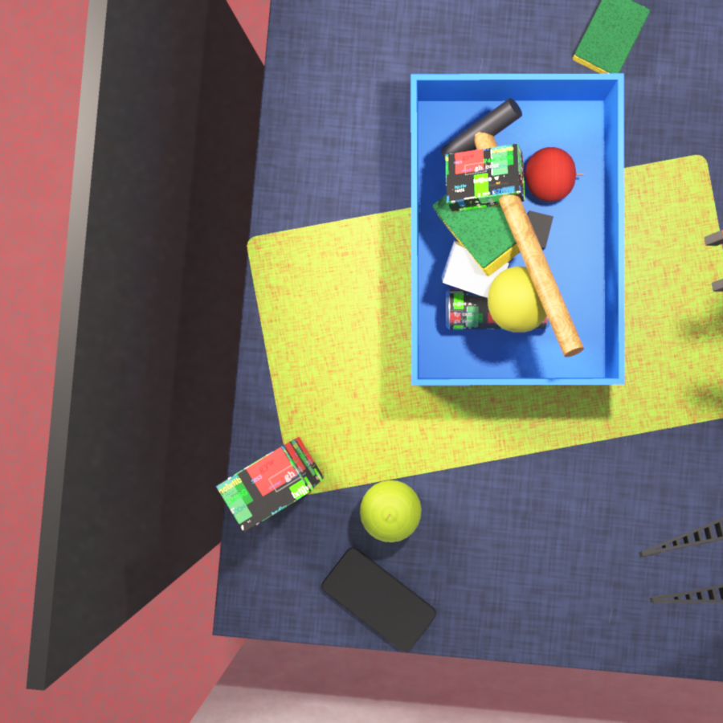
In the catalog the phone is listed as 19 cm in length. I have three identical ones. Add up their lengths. 57 cm
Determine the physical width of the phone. approximately 9 cm
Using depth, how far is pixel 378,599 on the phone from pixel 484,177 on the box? approximately 74 cm
